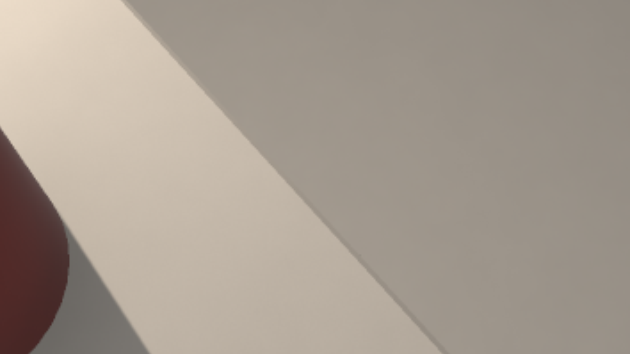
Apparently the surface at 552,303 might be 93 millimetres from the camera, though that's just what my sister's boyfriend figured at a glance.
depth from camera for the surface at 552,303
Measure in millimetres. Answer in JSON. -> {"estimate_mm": 1196}
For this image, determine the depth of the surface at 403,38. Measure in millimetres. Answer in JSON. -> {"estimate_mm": 1382}
